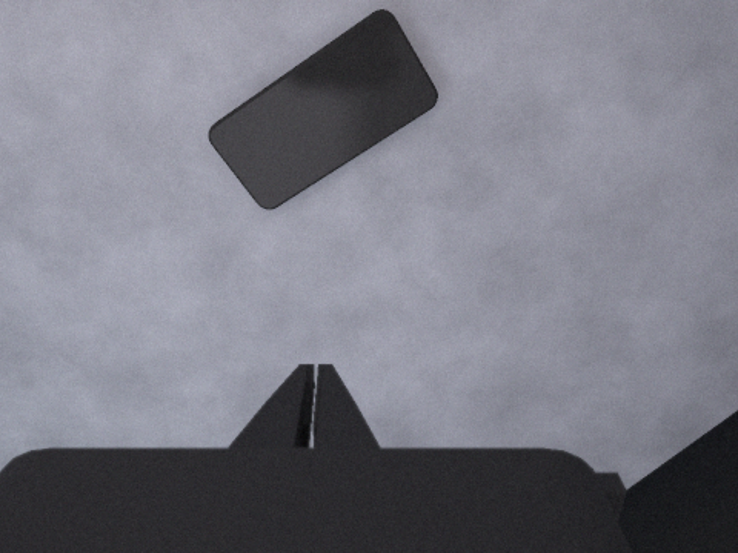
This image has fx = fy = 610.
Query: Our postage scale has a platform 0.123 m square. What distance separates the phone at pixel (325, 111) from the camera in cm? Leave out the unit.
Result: 39.1
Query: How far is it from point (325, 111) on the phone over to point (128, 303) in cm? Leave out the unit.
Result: 21.2
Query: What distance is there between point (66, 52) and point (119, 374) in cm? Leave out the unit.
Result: 24.6
